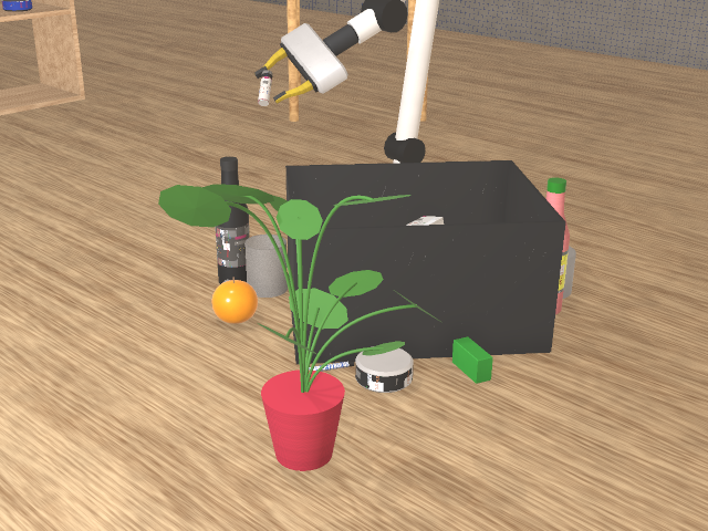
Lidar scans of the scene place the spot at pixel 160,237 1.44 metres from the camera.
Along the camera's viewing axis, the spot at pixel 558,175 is 1.74 metres out.
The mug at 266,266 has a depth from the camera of 1.22 metres.
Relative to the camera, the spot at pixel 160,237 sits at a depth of 1.44 metres.
